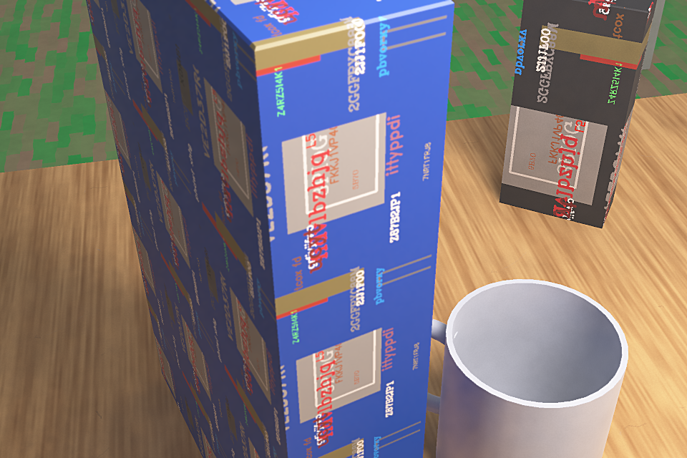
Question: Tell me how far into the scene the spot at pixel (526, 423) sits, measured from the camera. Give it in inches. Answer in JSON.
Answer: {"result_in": 16.4}

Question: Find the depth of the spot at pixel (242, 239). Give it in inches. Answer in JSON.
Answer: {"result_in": 11}

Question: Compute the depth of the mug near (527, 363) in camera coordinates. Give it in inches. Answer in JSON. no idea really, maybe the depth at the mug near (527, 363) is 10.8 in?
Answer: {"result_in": 20.2}

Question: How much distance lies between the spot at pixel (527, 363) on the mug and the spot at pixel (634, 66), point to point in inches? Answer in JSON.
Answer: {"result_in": 8.6}

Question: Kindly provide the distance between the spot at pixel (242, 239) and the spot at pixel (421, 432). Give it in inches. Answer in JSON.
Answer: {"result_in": 4.7}

